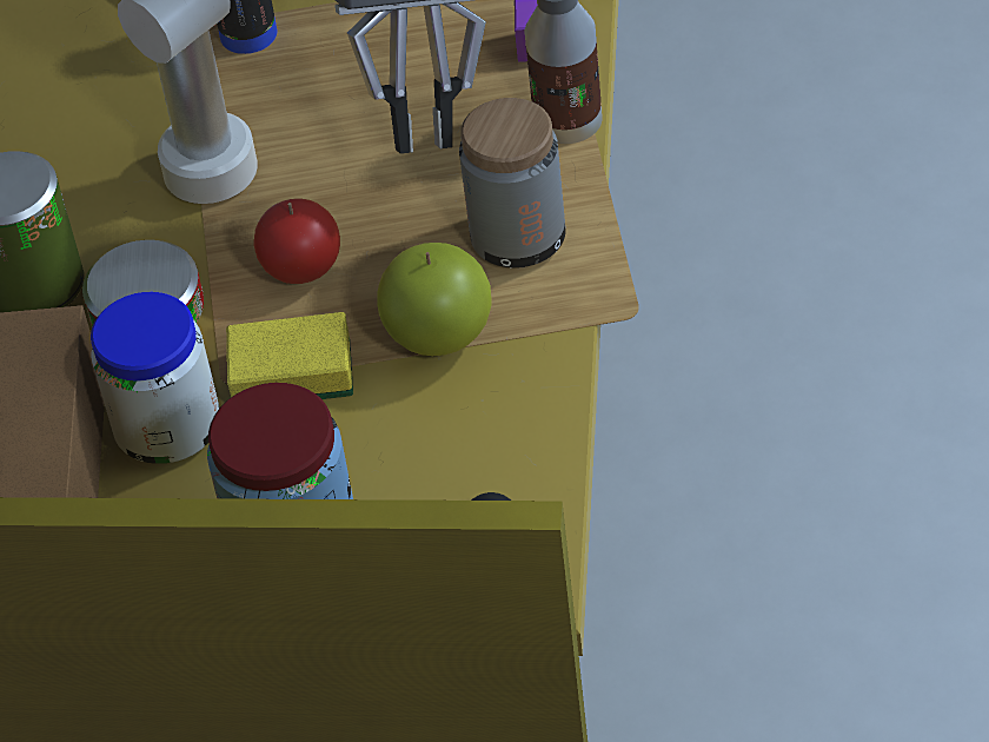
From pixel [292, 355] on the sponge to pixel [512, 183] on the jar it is 0.2 metres.
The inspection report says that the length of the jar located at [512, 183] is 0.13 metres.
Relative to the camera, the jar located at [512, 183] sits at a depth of 1.99 metres.
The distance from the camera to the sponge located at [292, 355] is 1.99 metres.
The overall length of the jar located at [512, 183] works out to 0.13 metres.
